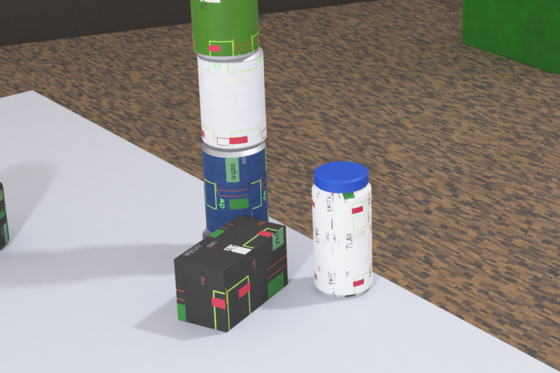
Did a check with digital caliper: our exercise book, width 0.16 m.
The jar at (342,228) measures 0.06 m across.
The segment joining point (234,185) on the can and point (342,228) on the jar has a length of 0.15 m.
